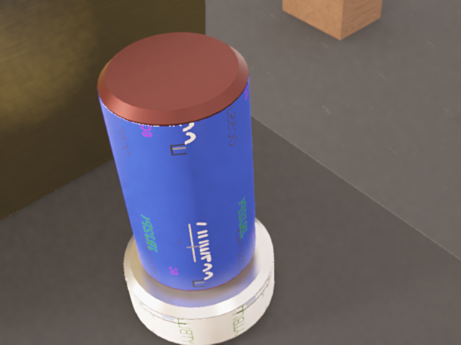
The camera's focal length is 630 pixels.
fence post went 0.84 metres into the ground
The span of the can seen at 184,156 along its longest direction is 0.13 metres.
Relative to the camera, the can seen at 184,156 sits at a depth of 0.27 metres.
